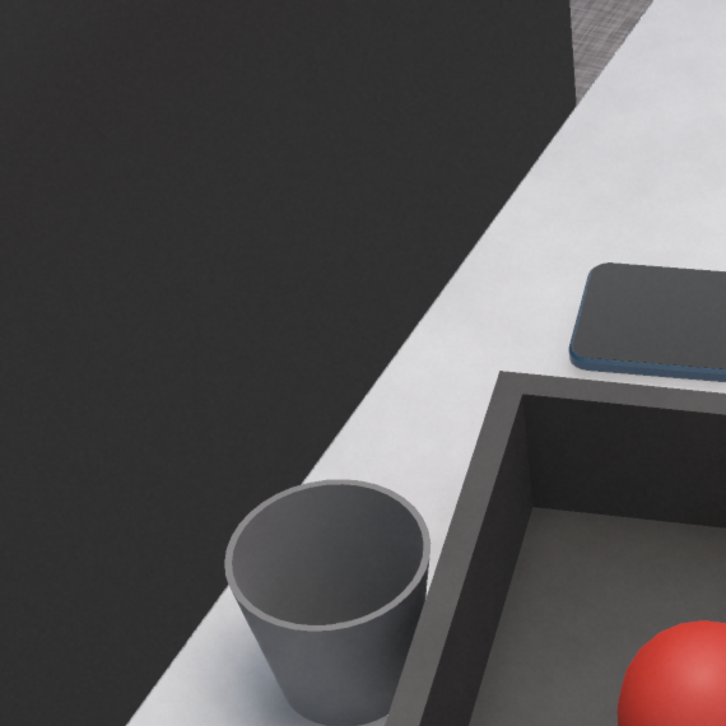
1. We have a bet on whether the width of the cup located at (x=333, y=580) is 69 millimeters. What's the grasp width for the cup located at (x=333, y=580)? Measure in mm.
83 millimeters.
